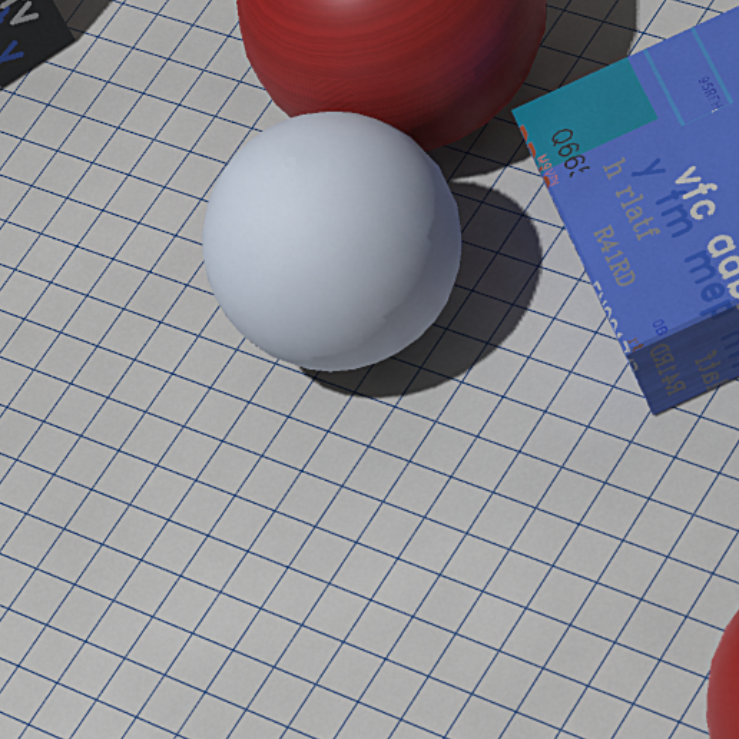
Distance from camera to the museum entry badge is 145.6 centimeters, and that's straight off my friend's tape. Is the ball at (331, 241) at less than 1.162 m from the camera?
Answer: yes
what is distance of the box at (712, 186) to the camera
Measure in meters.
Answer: around 0.82 m
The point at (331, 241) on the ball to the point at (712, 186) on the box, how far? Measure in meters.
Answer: around 0.083 m
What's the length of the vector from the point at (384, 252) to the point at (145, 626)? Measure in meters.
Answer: around 0.097 m
